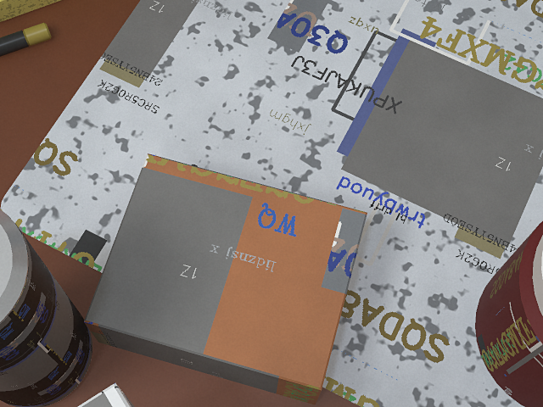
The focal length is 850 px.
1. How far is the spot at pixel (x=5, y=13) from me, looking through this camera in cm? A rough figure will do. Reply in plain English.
The camera is 47 cm from the spot at pixel (x=5, y=13).
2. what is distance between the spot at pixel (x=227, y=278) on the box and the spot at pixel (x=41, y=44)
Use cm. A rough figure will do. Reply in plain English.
19 cm
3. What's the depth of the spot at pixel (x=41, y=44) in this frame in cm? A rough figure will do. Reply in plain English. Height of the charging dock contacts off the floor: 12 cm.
47 cm.
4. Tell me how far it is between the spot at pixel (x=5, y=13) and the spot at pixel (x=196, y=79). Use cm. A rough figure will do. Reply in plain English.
Straight line: 11 cm.
